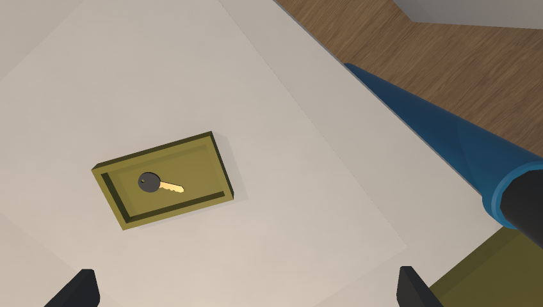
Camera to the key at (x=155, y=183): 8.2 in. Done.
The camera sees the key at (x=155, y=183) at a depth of 8.2 in.
